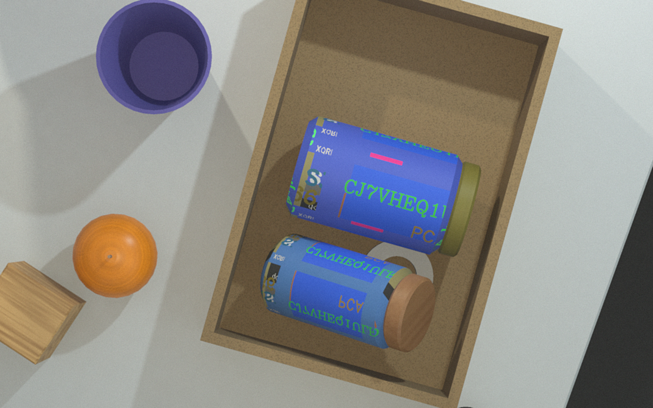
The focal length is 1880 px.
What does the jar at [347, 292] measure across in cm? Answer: 6
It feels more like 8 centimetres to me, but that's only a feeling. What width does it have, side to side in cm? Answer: 6
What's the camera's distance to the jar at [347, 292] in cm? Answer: 140
